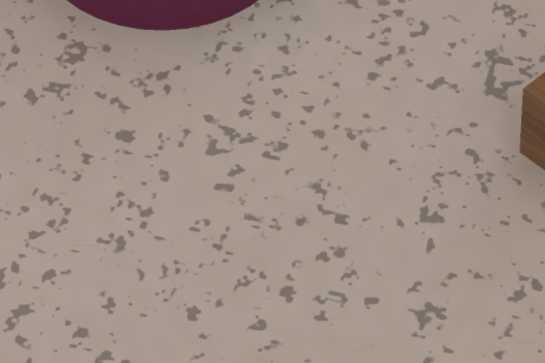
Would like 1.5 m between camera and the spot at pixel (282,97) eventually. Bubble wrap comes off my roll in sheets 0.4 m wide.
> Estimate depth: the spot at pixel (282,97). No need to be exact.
1.4 m.
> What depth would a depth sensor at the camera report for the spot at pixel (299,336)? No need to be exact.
1.3 m.
